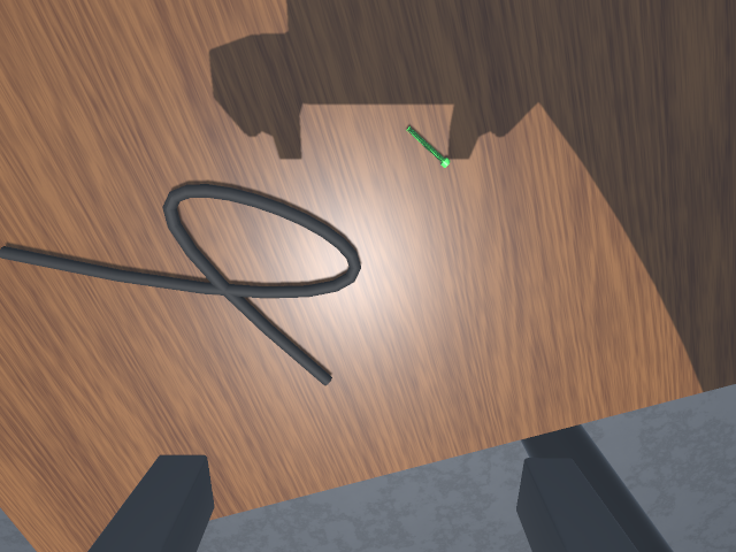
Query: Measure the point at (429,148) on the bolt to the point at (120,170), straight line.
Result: 158 millimetres
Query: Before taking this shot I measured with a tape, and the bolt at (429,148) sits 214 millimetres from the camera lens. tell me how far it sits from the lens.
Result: 214 millimetres
